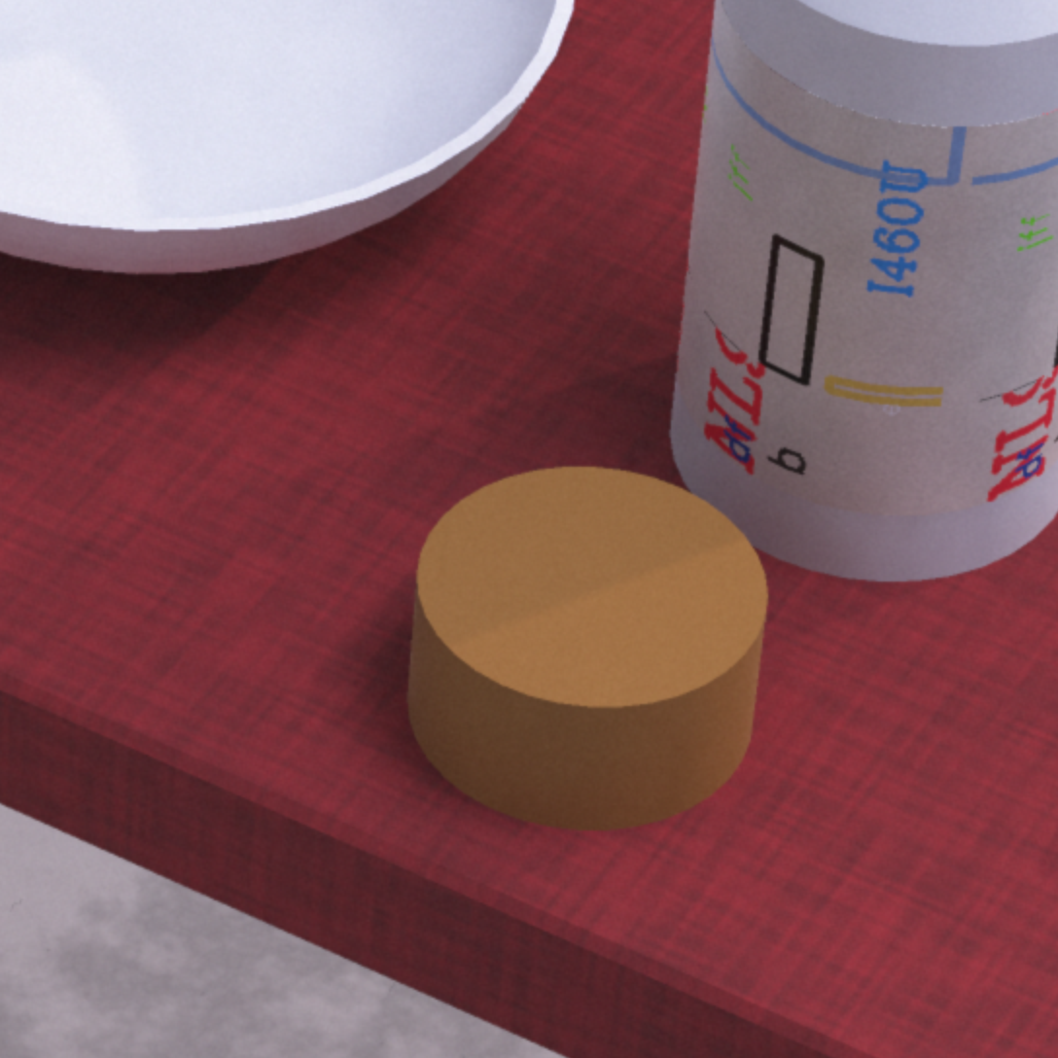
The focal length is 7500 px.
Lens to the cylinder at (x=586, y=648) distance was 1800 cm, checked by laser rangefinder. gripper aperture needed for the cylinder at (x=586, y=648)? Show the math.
1800 cm can't be right, so I'll go by the picture.
Distance: about 120.0 cm
Edge pixels: (412, 627), (758, 669)
Size in pixels = sqrt((758 - 412)^2 + (669 - 627)^2) = 349 px
Actual size = distance * size in pixels / focal length = 120.0 * 349 / 7500 = 5.6 cm
